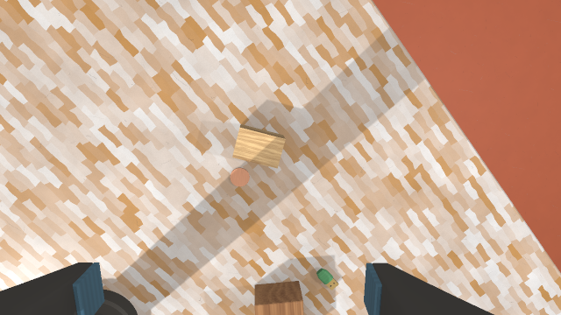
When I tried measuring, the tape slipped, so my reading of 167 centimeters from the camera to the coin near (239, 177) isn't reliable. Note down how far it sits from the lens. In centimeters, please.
Around 39.2 centimeters
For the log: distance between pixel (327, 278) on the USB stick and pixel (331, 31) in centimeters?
Around 28.8 centimeters
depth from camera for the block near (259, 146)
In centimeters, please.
Around 36 centimeters
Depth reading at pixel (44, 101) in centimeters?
Around 36.2 centimeters
